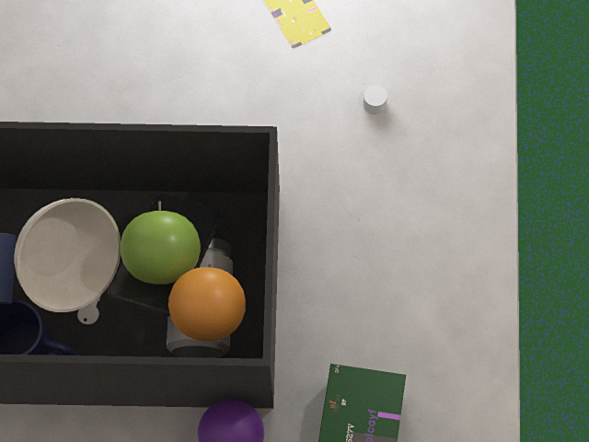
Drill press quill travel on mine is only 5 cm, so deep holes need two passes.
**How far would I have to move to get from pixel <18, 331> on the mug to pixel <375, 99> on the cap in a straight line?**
48 cm

